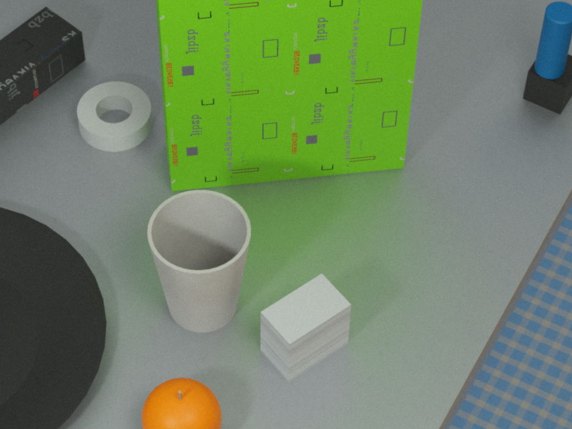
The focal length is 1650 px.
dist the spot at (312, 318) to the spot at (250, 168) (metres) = 0.2
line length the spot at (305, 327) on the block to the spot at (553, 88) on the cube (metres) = 0.3
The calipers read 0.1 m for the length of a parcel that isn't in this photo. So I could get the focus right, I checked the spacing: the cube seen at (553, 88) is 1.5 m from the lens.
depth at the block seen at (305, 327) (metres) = 1.3
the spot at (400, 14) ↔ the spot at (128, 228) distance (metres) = 0.3
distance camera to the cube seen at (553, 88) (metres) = 1.5
